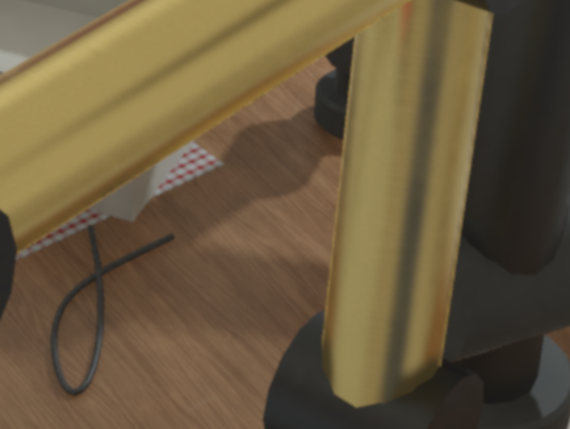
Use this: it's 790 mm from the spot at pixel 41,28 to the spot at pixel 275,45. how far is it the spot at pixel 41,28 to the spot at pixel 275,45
790 mm
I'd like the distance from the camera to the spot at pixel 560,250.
1057 mm
